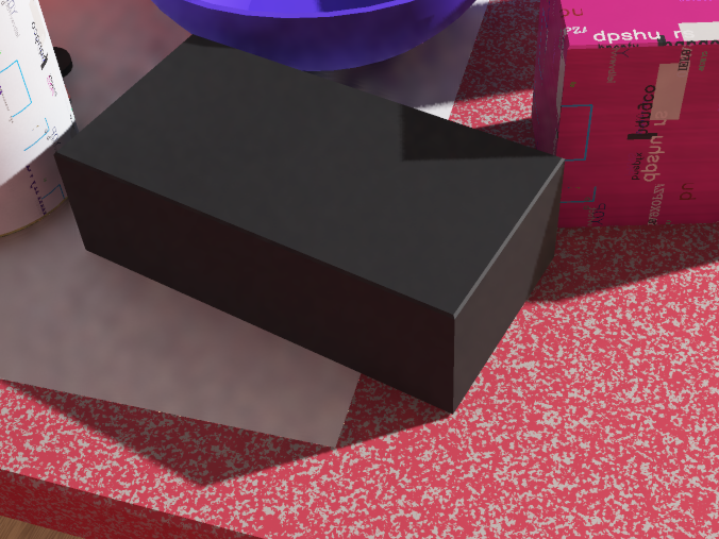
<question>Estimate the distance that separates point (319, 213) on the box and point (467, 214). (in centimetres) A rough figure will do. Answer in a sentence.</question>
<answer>The distance is about 4 centimetres.</answer>
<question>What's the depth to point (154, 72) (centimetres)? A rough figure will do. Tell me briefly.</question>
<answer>Looks like 39 centimetres.</answer>
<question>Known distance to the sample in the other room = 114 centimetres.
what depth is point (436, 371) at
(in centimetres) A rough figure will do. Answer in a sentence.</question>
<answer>I'd estimate 32 centimetres.</answer>
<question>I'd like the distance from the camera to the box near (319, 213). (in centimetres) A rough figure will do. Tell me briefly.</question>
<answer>Roughly 33 centimetres.</answer>
